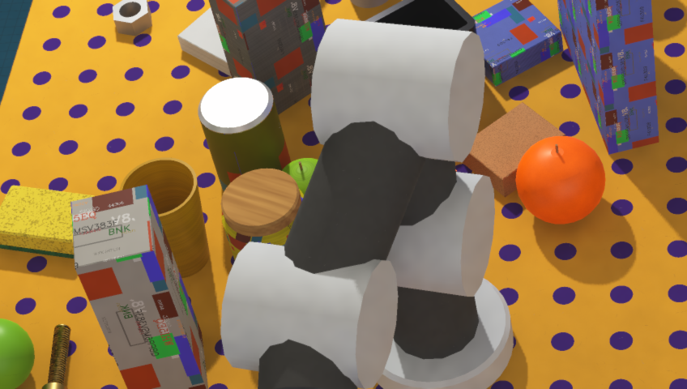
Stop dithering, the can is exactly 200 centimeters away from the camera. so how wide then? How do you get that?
Distance from the camera = 200.0 cm (as stated)
Edge pixels: (206, 141), (278, 118)
Size in pixels = √((278 - 206)² + (141 - 118)²) = 76 px
Focal length ≈ 1830 px
Physical size = distance from the camera × size in pixels / focal length = 200.0 × 76 / 1830 = 8.3 cm
